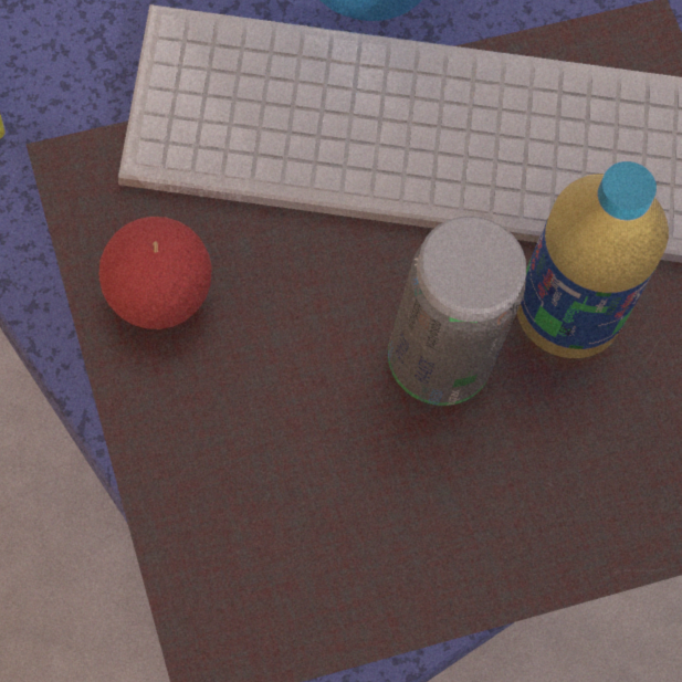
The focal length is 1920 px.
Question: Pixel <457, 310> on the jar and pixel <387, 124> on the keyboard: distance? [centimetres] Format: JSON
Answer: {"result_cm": 22.2}

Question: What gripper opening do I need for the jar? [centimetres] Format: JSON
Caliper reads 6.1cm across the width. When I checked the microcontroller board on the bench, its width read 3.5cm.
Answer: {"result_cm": 6.1}

